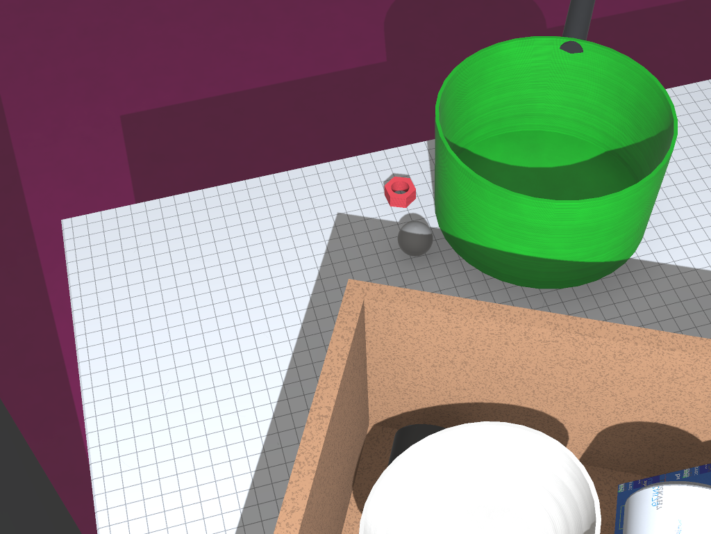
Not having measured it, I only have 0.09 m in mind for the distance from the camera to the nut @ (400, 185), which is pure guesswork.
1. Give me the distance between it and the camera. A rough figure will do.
about 0.94 m
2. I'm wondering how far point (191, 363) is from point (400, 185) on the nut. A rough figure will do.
about 0.26 m
